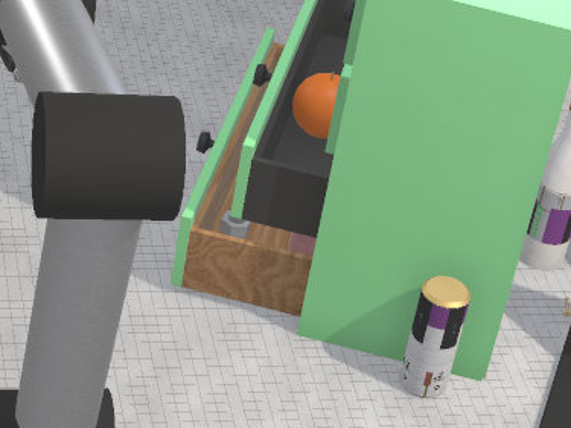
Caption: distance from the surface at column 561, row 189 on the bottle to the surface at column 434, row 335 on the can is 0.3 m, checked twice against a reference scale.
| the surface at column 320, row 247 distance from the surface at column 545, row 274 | 0.4 m. |
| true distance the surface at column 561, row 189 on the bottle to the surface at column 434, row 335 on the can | 0.3 m. |
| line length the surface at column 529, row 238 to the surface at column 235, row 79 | 0.5 m. |
